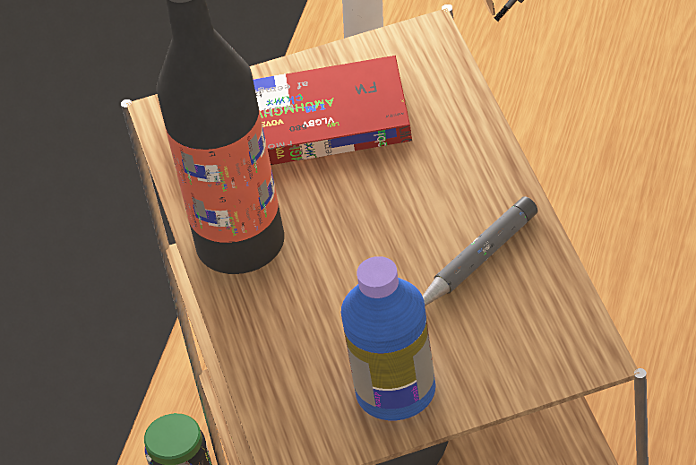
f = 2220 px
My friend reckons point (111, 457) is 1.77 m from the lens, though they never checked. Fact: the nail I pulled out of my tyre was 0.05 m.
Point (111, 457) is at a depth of 3.49 m.
